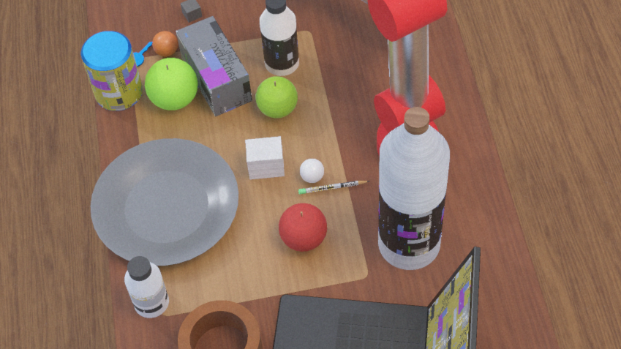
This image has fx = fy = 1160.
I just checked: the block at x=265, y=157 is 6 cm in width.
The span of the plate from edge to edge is 25 cm.
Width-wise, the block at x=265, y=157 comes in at 6 cm.
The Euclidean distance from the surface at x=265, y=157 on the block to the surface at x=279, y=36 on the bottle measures 22 cm.
